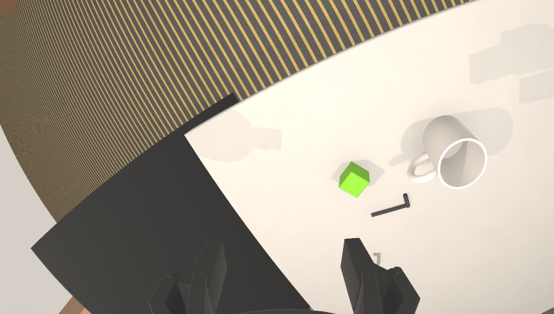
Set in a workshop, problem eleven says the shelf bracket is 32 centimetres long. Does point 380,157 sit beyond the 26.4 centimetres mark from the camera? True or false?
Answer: true
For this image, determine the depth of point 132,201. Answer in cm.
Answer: 56
